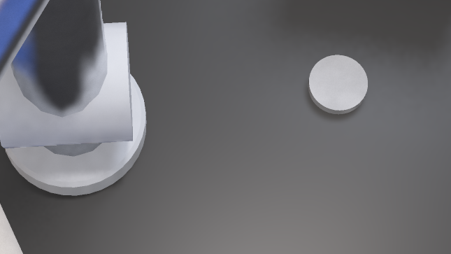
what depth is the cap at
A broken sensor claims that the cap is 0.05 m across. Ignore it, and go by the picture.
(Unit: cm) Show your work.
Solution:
Actual size ≈ 5.6 cm
Endpoints: (308, 84), (367, 84)
Apparent size = 367 - 308 = 59 px
Focal length ≈ 1450 px
Distance from the camera = focal length · actual size / apparent size = 1450 · 5.6 / 59 = 137.6 cm
